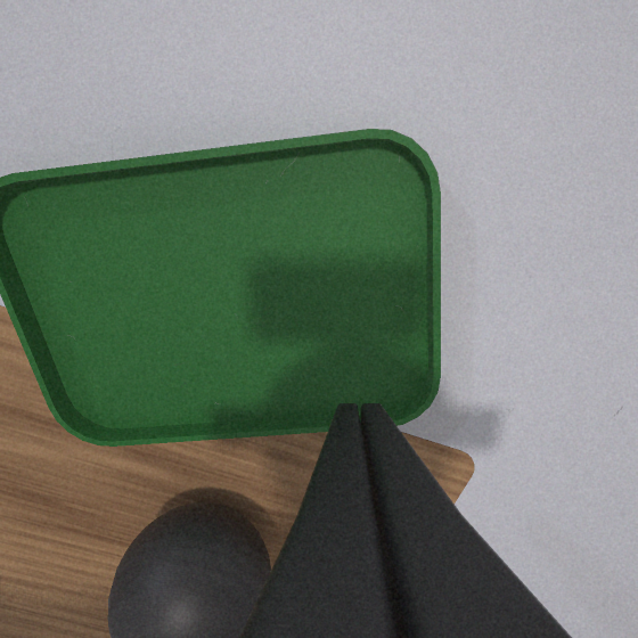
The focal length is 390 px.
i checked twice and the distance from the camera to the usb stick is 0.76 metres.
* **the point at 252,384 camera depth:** 0.17 metres
